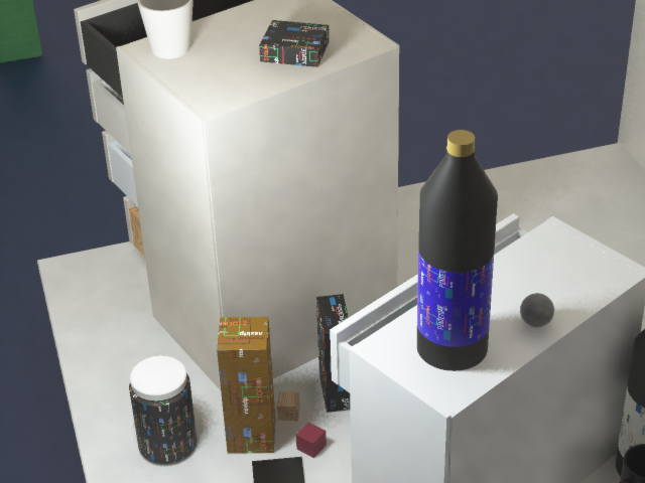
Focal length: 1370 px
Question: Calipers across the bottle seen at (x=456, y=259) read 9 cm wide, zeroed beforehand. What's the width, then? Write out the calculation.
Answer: Real span ≈ 9.0 cm (given)
Answer: 9.0 cm
